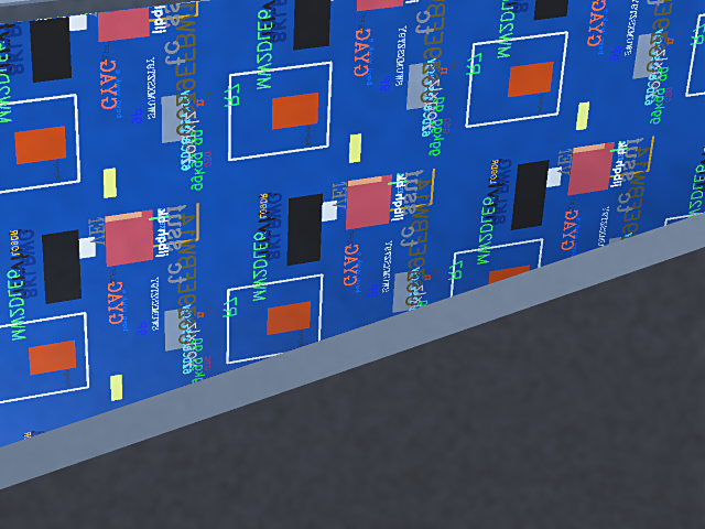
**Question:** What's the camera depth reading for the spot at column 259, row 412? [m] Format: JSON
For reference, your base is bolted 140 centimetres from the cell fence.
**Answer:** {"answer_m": 0.688}

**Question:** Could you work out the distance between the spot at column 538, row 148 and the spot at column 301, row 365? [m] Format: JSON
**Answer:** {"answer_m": 0.288}

